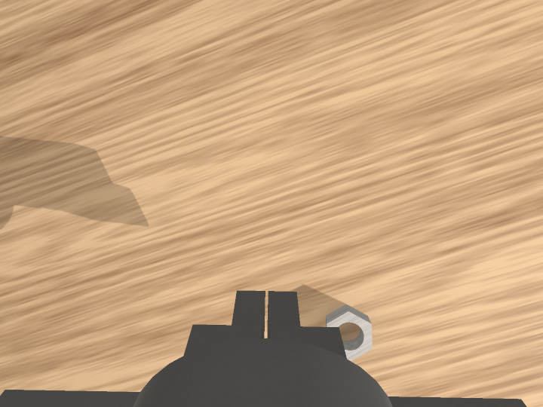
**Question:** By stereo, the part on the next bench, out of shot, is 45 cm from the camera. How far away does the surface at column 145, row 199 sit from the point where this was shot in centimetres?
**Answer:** 17.3 cm

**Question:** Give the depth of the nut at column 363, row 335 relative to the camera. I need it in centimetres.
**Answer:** 15.5 cm

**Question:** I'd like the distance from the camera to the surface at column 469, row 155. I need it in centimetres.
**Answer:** 15.6 cm

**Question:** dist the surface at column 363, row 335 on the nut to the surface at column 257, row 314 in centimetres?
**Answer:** 6.4 cm

